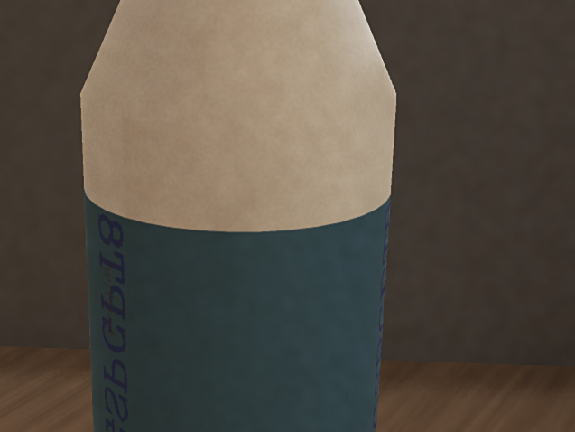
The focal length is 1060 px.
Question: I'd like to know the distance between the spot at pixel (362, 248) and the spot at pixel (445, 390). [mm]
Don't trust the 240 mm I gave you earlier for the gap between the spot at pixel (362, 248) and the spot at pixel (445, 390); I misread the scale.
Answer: 193

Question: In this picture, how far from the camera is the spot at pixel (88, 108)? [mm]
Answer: 194

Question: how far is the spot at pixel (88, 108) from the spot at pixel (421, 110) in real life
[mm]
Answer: 197

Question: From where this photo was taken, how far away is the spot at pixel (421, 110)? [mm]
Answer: 372

